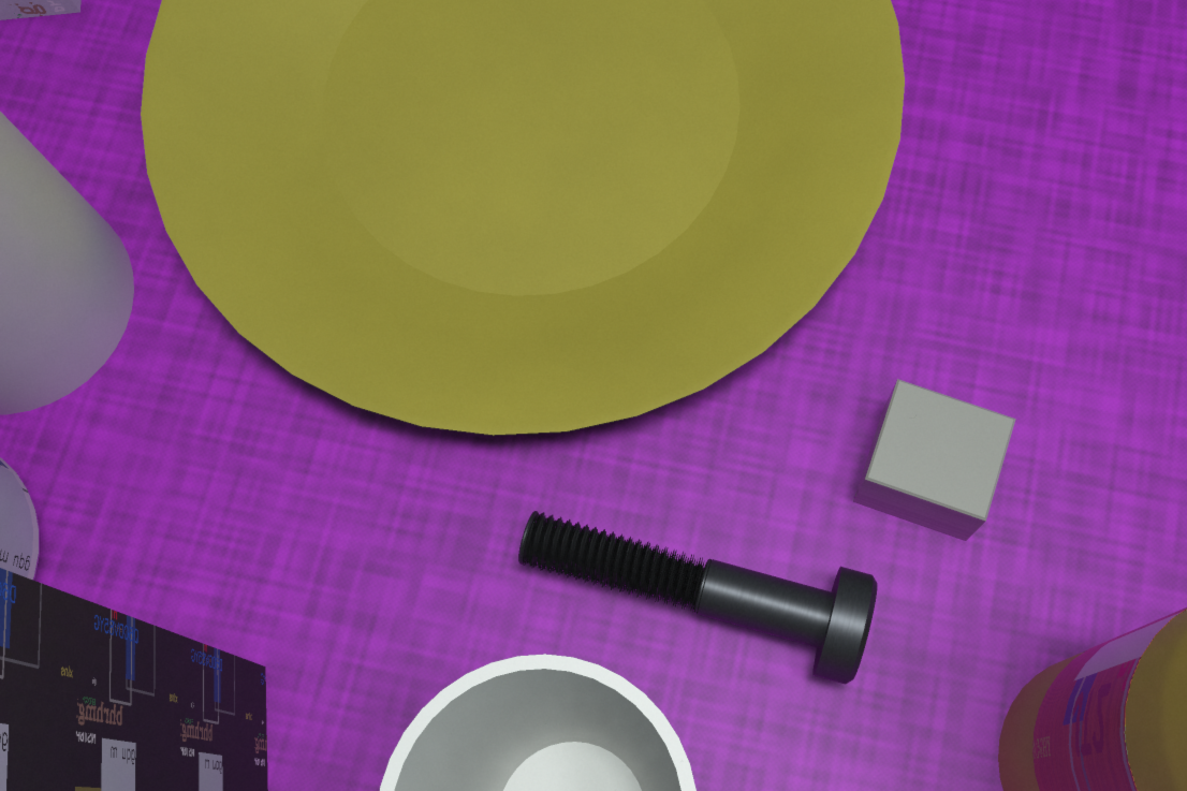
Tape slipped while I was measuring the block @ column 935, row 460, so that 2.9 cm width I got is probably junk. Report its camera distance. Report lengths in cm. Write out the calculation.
Physical span ~ 3.5 cm
Edge pixels: (873, 440), (996, 481)
Span in pixels = sqrt((996 - 873)**2 + (481 - 440)**2) = 130 px
Focal length ~ 1370 px
Depth = focal length * physical span / span in pixels = 1370 * 3.5 / 130 = 36.9 cm
